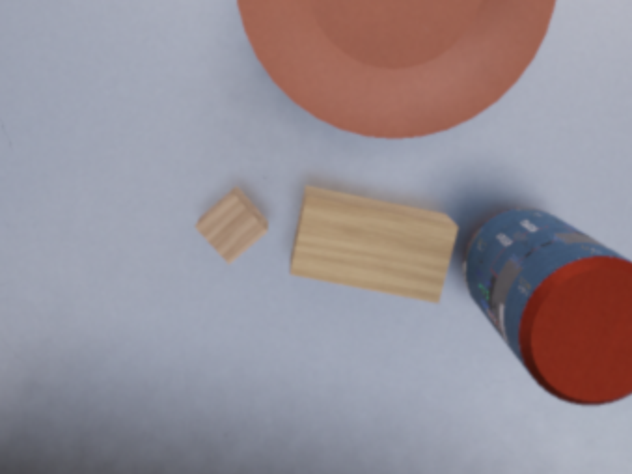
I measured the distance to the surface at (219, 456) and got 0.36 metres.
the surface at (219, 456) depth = 0.36 metres.
